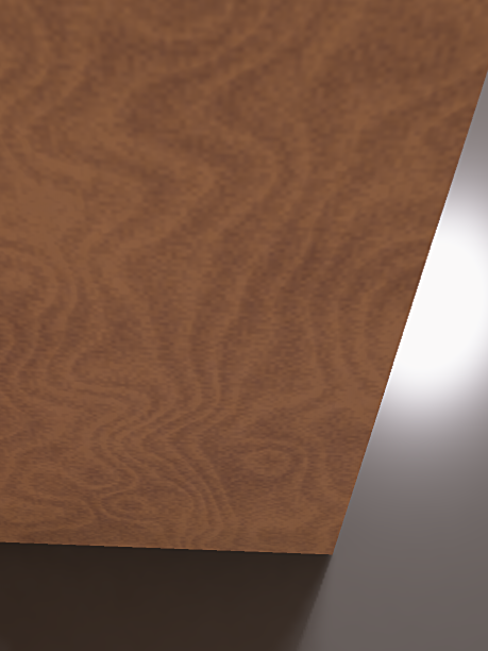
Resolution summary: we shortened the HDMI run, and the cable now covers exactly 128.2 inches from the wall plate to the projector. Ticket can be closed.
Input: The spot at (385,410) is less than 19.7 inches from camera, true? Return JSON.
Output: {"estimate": true}
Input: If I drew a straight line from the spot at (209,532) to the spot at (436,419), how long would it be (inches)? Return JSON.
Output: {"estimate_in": 4.7}
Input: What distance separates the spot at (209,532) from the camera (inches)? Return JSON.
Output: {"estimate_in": 12.2}
